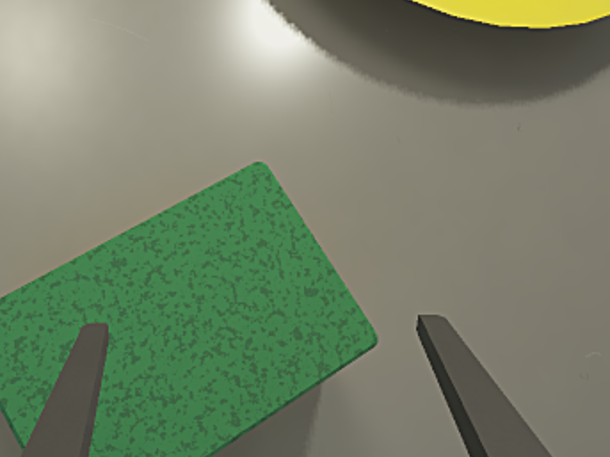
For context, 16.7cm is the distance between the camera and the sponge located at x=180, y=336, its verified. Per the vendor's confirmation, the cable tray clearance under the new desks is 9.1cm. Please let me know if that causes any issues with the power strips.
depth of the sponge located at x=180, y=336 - 16.7cm
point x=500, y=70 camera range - 27.2cm
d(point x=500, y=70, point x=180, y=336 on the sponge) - 17.2cm
